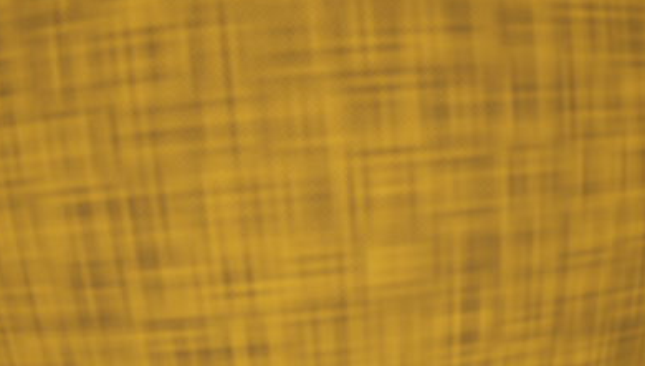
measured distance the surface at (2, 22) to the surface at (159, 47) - 5.4 centimetres
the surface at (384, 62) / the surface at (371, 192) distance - 4.1 centimetres
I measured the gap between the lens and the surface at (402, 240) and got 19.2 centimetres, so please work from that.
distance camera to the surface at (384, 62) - 18.1 centimetres
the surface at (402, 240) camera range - 19.2 centimetres
